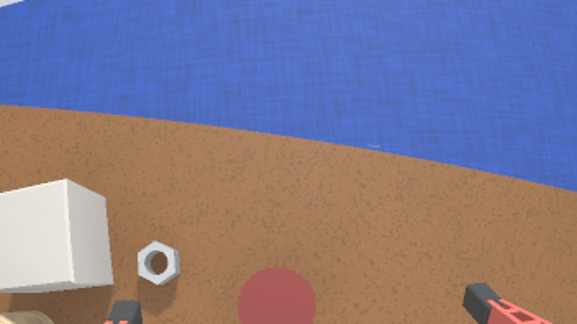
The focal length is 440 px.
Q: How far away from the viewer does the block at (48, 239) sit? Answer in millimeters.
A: About 145 millimeters from the camera.
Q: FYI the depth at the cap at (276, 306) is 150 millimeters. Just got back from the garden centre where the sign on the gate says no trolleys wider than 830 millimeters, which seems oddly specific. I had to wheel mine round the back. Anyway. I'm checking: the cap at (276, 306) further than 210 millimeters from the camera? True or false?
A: False
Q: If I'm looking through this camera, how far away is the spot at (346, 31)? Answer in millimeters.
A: 214 millimeters.
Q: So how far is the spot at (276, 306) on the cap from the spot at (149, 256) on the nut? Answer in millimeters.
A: It comes to 64 millimeters.
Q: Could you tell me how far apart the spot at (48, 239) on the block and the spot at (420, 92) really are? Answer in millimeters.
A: Straight line: 175 millimeters.
